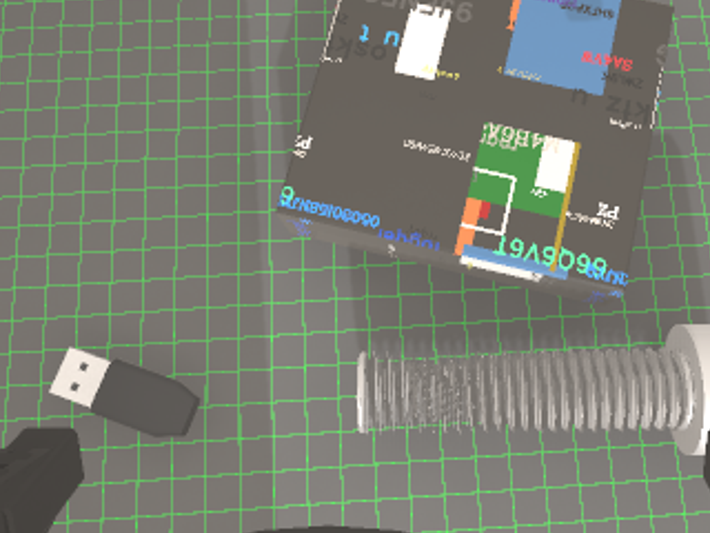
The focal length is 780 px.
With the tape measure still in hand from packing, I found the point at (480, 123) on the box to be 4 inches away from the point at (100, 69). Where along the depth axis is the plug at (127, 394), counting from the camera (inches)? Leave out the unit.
7

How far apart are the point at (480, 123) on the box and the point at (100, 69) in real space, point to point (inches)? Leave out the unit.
4

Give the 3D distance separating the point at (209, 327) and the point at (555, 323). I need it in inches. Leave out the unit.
3

